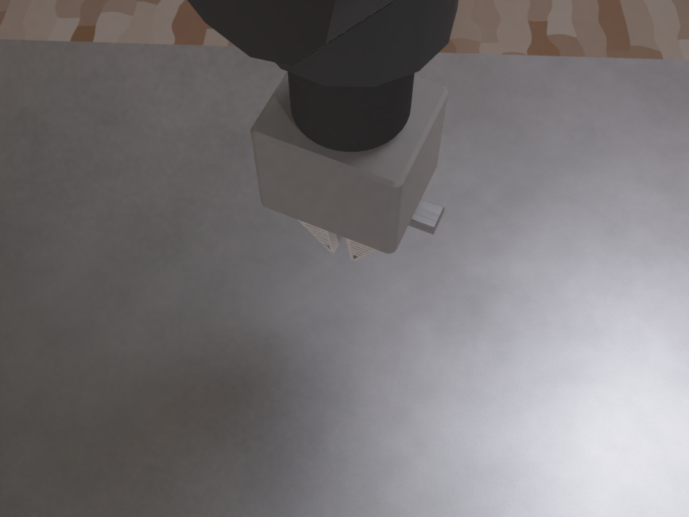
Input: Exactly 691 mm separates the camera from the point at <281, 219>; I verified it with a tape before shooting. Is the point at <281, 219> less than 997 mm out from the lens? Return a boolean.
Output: true
